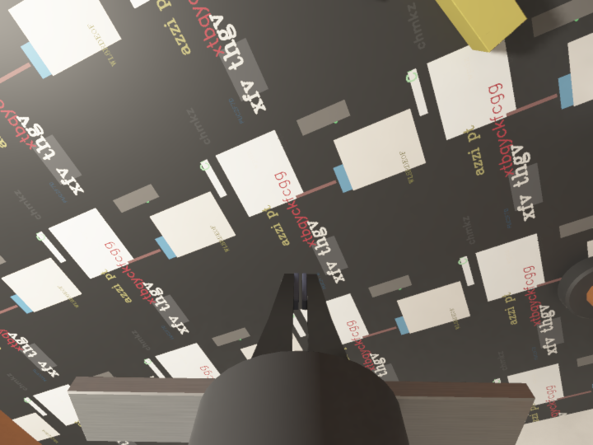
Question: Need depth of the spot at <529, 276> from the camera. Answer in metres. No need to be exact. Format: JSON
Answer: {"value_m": 0.49}

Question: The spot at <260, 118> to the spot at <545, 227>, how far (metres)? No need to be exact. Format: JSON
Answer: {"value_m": 0.36}

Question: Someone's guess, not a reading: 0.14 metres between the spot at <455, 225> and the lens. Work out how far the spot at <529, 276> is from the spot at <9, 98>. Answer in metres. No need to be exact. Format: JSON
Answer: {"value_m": 0.65}

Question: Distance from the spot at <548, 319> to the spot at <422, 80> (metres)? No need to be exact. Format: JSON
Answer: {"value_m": 0.38}

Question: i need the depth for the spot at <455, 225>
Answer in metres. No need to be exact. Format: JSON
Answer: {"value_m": 0.46}

